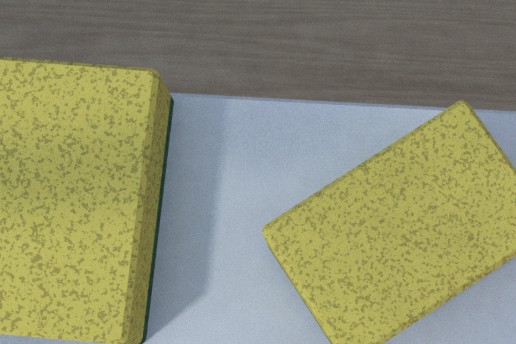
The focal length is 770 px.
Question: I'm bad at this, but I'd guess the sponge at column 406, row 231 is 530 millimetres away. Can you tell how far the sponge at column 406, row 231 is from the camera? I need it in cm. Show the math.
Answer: Real size ≈ 5.9 cm
Edges: (363, 162), (452, 297)
Size in pixels = √((452 − 363)² + (297 − 162)²) = 162 px
Distance from the camera = focal length × real size / size in pixels = 770 × 5.9 / 162 = 28.0 cm
